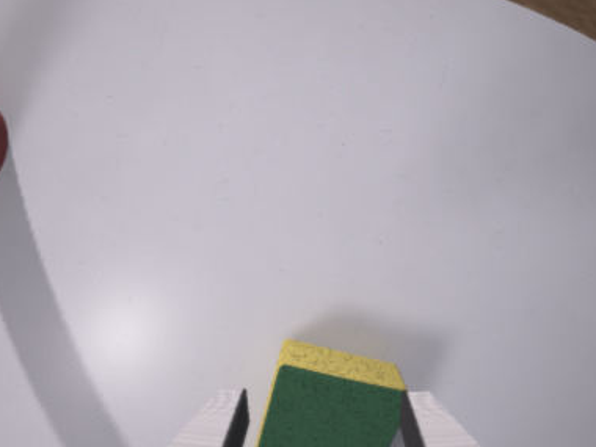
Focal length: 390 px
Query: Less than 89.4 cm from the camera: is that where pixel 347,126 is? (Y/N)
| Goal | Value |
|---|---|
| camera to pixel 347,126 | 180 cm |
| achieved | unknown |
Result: Y
